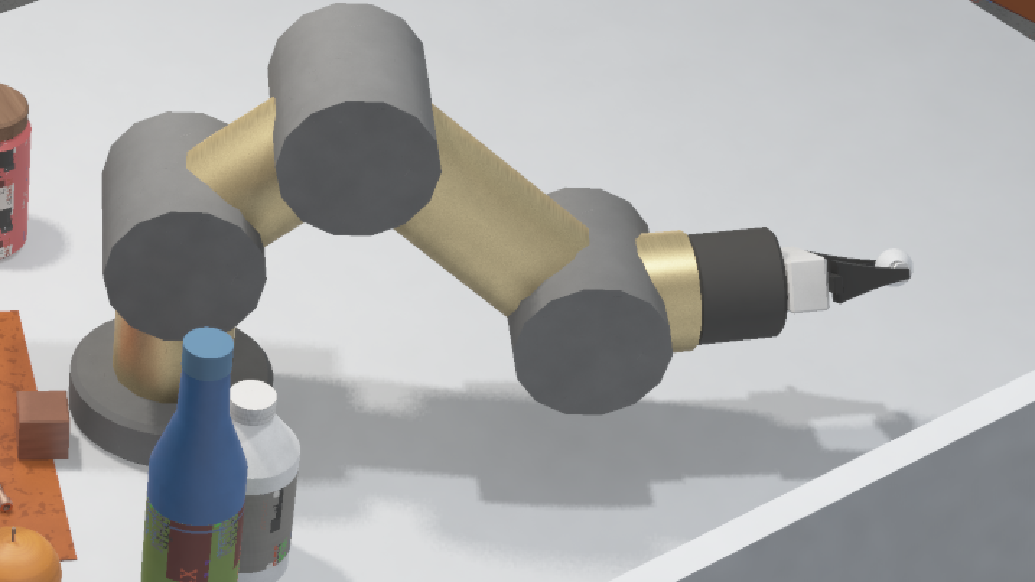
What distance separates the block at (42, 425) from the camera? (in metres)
The distance between the lens and the block at (42, 425) is 2.33 m.
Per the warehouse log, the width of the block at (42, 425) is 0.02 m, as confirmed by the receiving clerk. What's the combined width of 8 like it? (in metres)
That would be 0.16 m.
